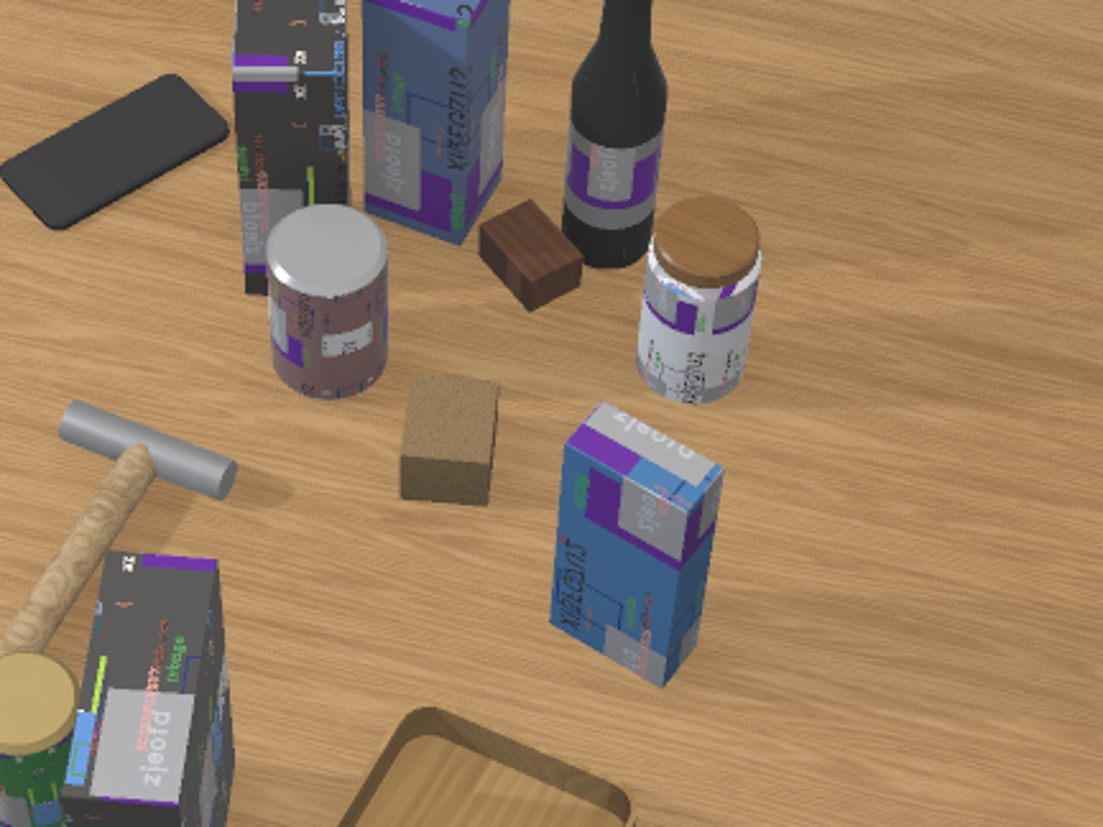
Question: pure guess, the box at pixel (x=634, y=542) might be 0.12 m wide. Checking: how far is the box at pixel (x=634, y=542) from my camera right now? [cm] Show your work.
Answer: Real size ≈ 9.0 cm
Endpoints: (558, 533), (707, 556)
Apparent size = √((707 - 558)² + (556 - 533)²) = 151 px
Focal length ≈ 2900 px
Depth = focal length · real size / apparent size = 2900 · 9.0 / 151 = 172.8 cm
